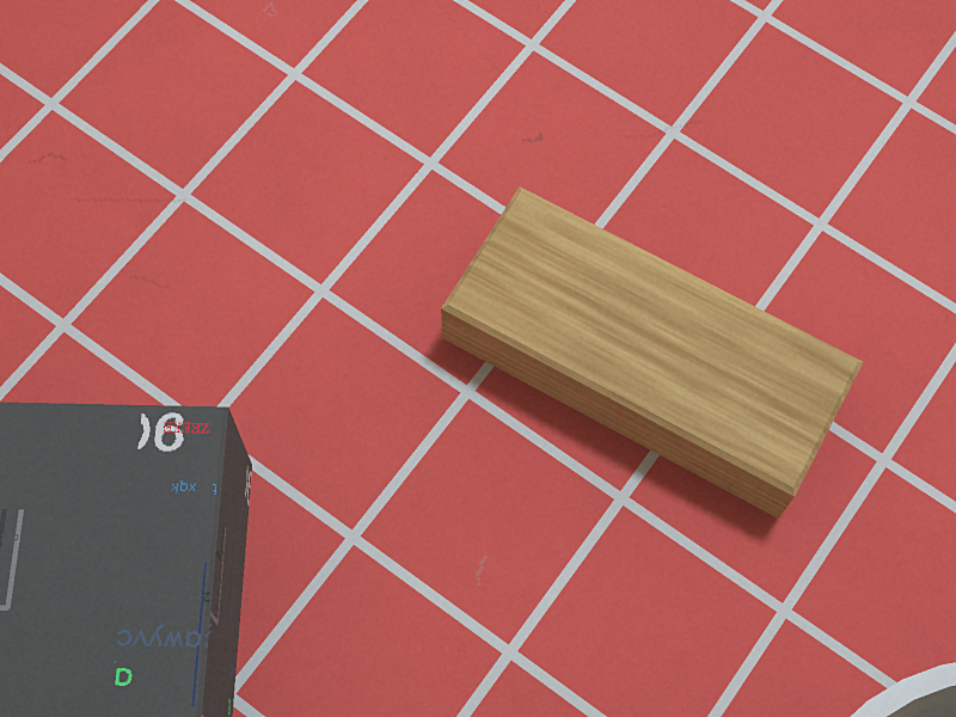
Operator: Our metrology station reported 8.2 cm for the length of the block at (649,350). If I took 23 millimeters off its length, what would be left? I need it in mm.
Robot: It works out to 59 millimeters.
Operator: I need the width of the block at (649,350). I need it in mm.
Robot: Width-wise, the block at (649,350) comes in at 37 millimeters.
